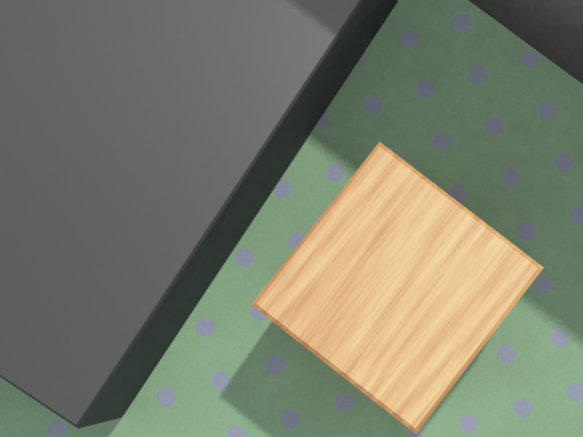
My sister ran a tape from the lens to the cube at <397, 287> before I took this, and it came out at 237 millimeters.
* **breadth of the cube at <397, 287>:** 46 millimeters
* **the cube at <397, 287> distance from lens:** 237 millimeters
